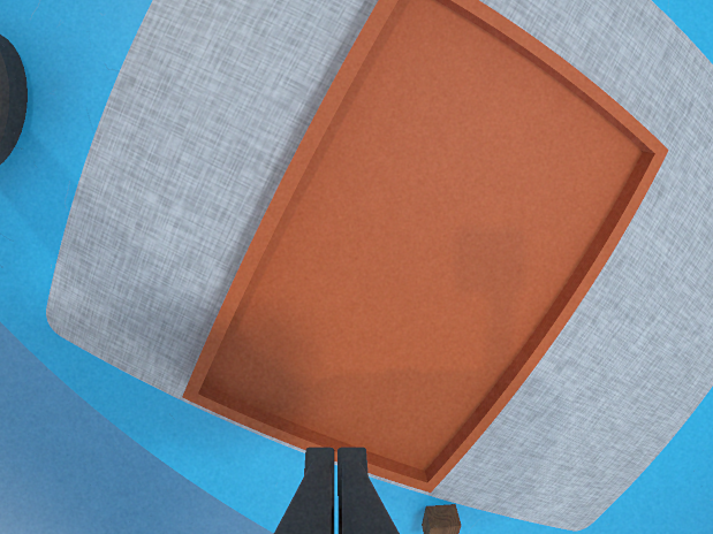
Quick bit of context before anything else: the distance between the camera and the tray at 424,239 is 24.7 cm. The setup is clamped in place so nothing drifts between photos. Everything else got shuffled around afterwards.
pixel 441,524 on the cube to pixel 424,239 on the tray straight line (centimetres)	22.1
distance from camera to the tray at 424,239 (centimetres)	24.7
